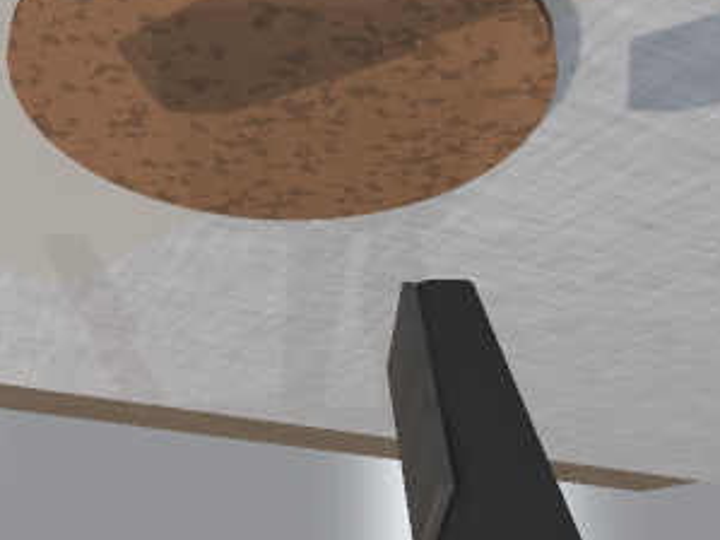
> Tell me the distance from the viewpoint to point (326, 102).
14.5 centimeters
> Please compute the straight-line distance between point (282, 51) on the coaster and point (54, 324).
17.1 centimeters
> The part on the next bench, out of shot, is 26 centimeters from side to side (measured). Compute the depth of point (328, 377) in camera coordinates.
32.2 centimeters
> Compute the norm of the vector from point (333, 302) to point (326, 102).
11.1 centimeters
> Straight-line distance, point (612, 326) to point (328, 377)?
10.5 centimeters
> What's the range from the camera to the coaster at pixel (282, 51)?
13.1 centimeters
